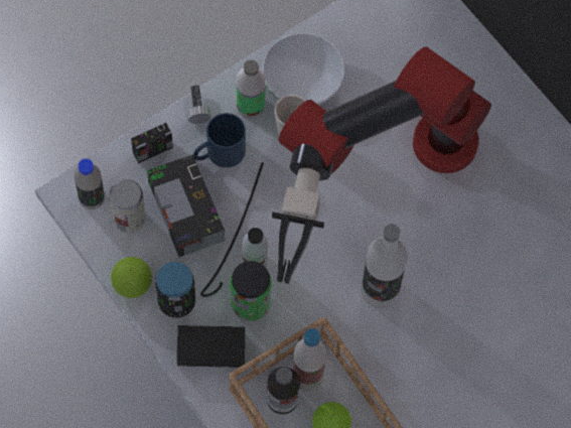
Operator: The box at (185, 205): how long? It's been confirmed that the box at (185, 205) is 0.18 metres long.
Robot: 0.18 metres
